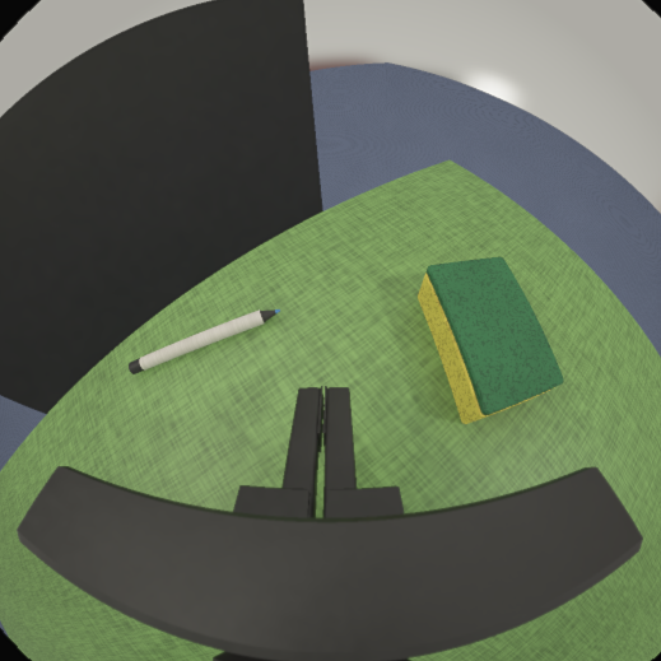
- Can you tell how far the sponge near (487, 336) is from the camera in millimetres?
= 139
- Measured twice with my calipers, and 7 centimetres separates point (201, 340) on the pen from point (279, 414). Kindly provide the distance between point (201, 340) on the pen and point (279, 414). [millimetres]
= 70
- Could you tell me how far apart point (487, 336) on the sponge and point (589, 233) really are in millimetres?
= 1935
